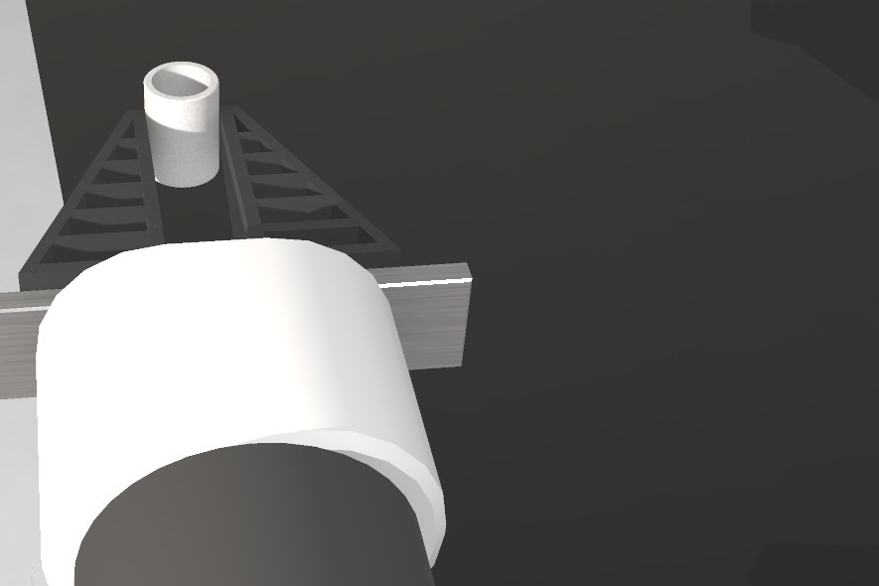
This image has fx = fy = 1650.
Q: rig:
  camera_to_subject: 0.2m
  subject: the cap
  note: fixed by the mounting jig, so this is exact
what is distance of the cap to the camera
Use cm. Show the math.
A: Depth = 20.0 cm, as given
No estimate is needed, so the answer is 20.0 cm.
